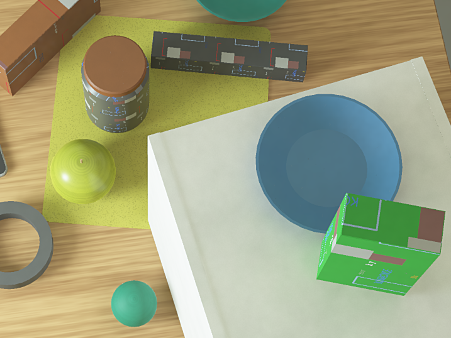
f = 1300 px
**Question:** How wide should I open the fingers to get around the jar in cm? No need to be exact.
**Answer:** 8 cm

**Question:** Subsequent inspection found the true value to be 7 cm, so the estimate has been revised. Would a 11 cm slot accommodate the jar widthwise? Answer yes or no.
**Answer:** Yes

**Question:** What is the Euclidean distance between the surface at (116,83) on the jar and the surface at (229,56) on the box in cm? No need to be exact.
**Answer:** 17 cm

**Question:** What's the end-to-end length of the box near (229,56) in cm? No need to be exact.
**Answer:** 18 cm

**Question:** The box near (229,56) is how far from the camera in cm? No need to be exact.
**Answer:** 147 cm

